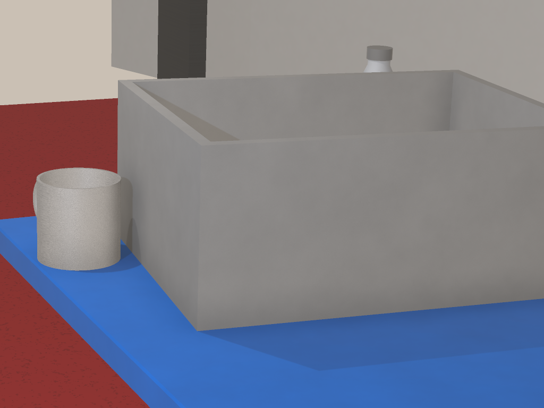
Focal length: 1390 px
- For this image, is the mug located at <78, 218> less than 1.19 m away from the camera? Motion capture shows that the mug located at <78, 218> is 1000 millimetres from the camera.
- Yep.
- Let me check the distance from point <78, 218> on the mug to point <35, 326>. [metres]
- ~1.59 m.
